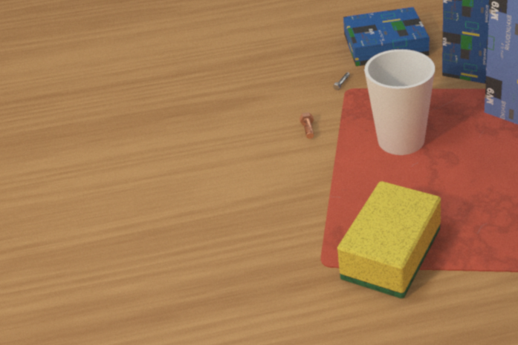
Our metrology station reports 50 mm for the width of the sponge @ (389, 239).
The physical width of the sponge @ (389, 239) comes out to 50 mm.
